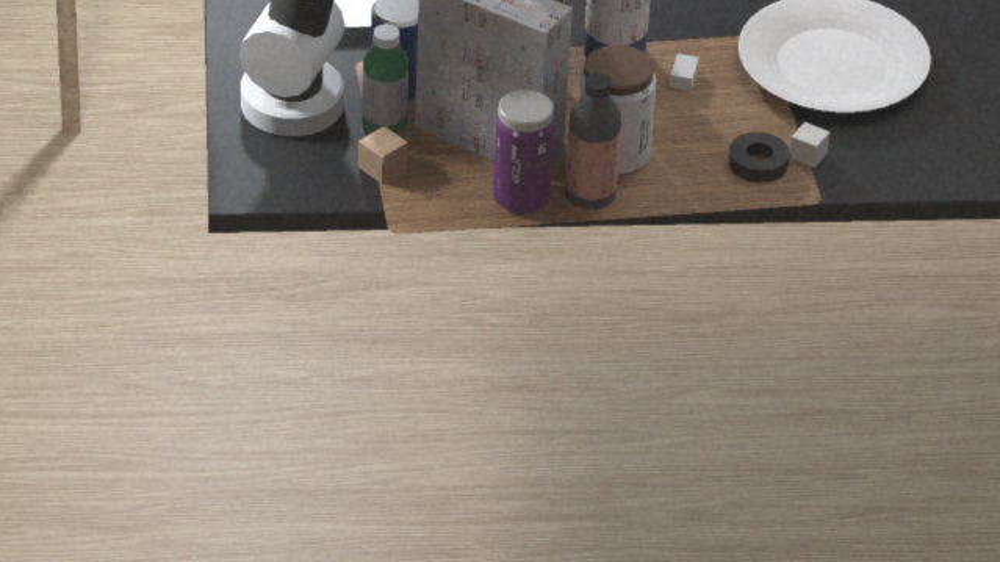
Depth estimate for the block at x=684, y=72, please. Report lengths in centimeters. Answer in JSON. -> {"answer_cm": 452}
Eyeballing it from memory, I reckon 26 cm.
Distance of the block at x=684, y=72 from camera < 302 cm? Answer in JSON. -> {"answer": false}
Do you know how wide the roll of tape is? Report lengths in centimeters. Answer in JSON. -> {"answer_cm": 7}
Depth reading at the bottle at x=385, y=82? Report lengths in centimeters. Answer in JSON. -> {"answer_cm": 439}
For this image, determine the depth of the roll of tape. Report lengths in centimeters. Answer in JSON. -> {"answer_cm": 438}
